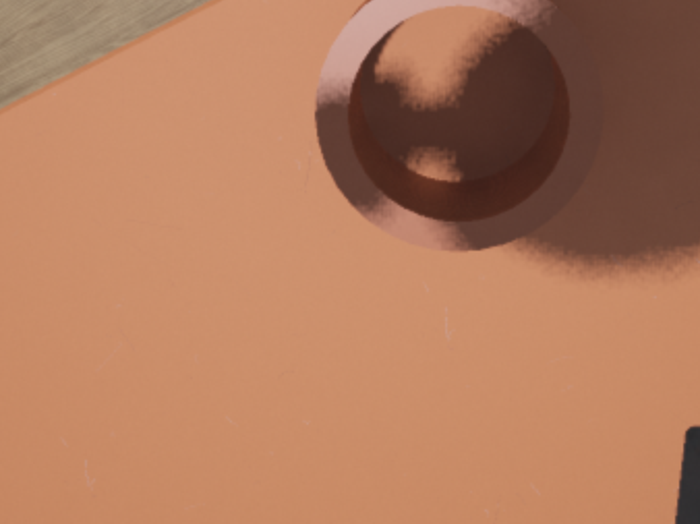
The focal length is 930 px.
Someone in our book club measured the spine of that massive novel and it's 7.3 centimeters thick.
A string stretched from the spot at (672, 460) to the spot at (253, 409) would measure 18.6 centimeters.
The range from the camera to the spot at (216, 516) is 44.6 centimeters.
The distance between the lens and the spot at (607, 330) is 39.1 centimeters.
